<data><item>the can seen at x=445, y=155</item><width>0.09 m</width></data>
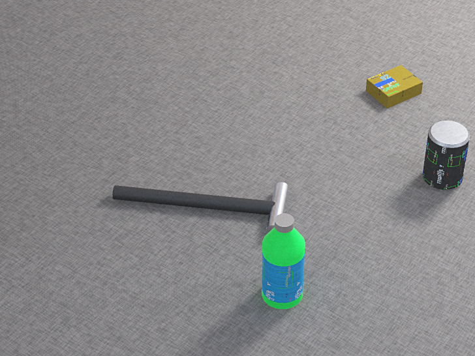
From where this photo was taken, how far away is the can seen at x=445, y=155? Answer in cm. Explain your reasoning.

Actual size = 9.0 cm (given)
Endpoints: (425, 152), (466, 158)
Size in the image = sqrt((466 - 425)^2 + (158 - 152)^2) = 41 px
Focal length ≈ 1090 px
Distance = focal length * actual size / size in the image = 1090 * 9.0 / 41 = 239.3 cm
